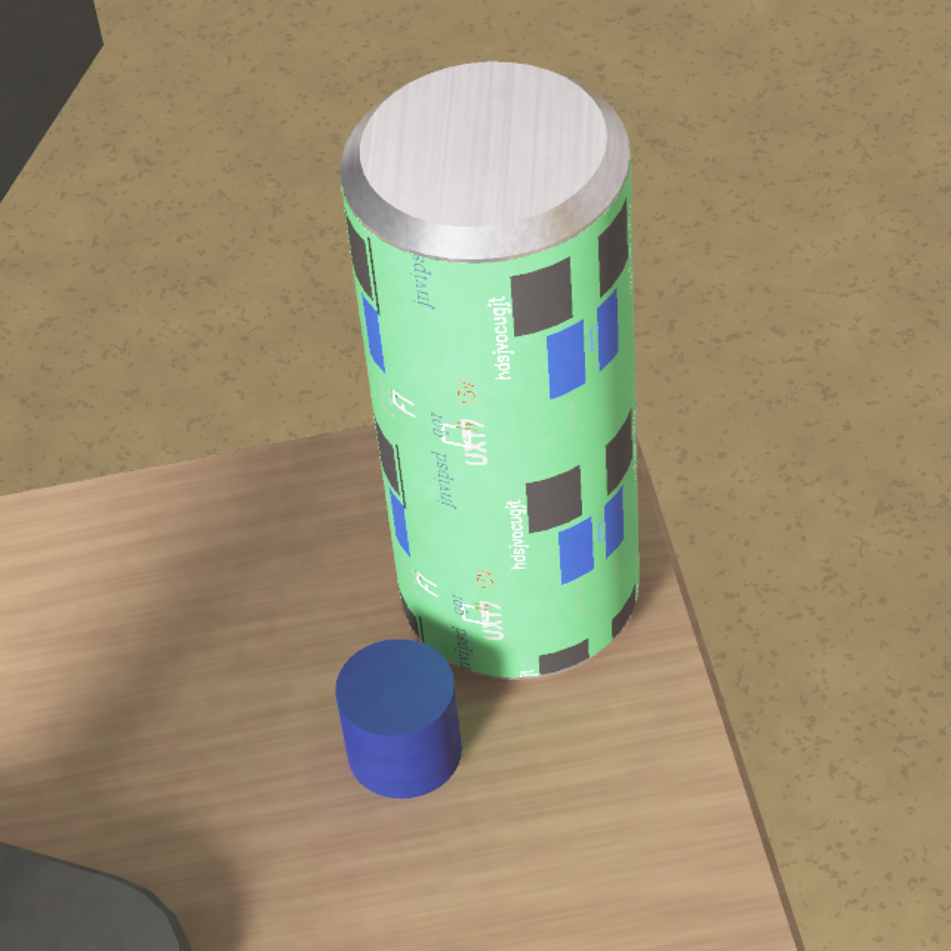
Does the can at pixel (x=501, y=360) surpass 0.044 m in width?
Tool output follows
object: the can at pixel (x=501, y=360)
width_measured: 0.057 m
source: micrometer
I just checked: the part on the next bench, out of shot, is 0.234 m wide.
yes
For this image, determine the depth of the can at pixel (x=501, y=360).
0.488 m
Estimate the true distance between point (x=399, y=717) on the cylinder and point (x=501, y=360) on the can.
0.096 m
